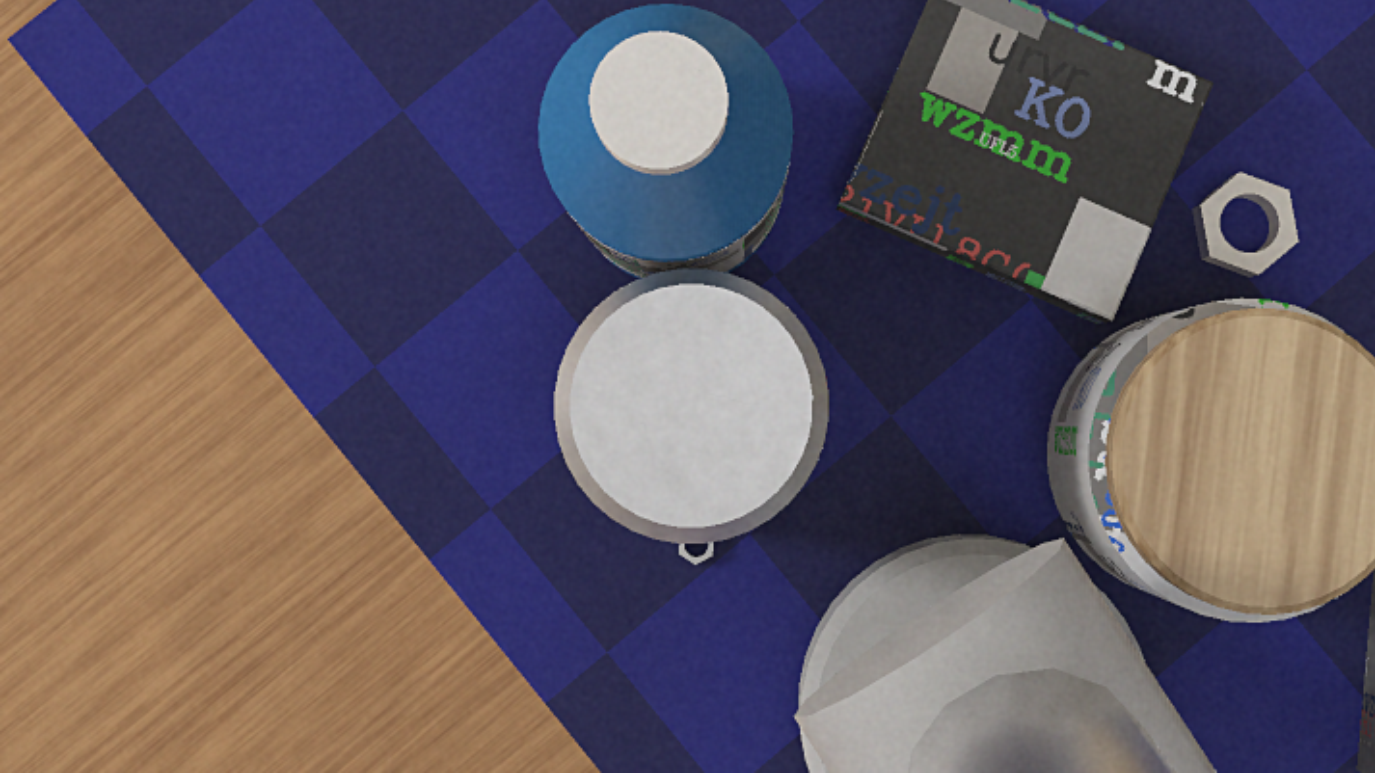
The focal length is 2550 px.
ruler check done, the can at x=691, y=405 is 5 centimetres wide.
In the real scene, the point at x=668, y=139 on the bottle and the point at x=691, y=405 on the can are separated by 6.5 centimetres, point to point.
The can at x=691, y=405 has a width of 5 centimetres.
